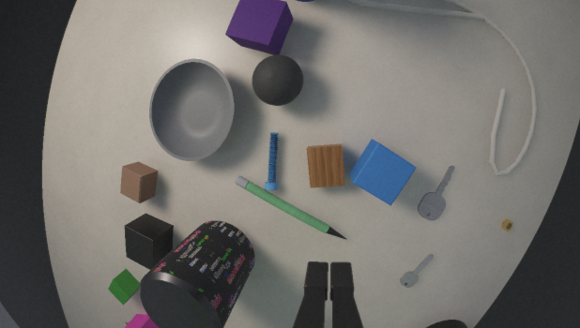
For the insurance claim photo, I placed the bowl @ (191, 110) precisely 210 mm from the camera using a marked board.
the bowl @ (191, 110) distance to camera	210 mm
